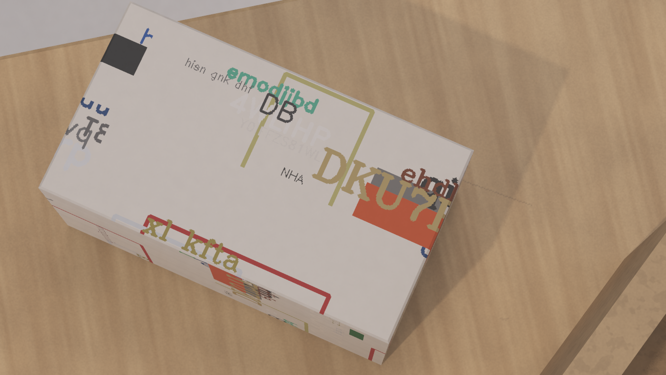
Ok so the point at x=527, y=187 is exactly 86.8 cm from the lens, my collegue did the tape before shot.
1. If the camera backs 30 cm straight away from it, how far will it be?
116.8 cm
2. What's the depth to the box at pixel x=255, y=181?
About 77 cm
